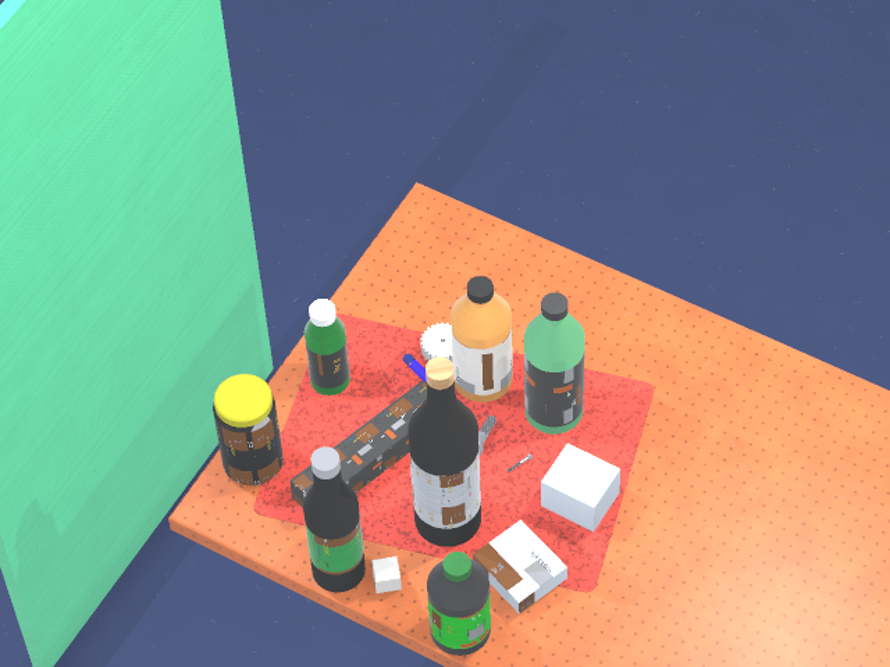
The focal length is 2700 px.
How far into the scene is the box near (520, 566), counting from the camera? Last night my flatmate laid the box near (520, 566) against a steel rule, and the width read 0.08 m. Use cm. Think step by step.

Actual span ≈ 8.0 cm (from the question)
Edges: (493, 585), (546, 546)
Span in the image = sqrt((546 - 493)^2 + (585 - 546)^2) = 66 px
Depth = focal length * actual span / span in the image = 2700 * 8.0 / 66 = 327.3 cm
